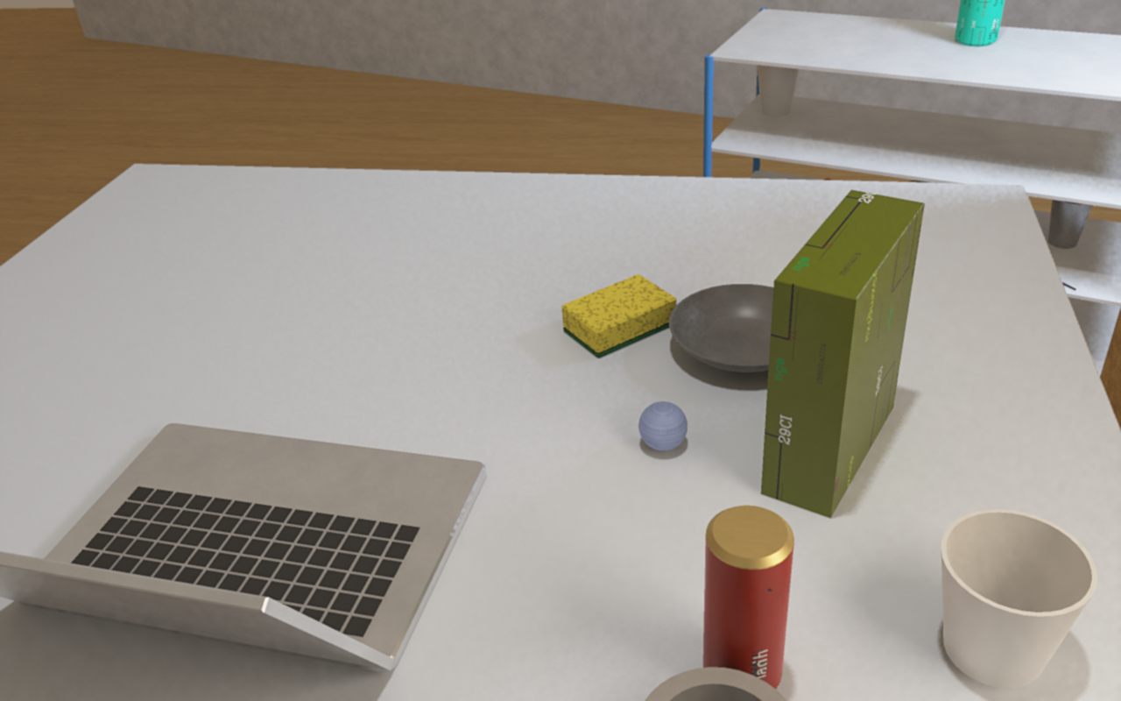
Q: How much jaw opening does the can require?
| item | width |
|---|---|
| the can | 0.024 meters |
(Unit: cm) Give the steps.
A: True span: about 2.4 cm (your figure)
There's nothing to calculate: the width is 2.4 cm.
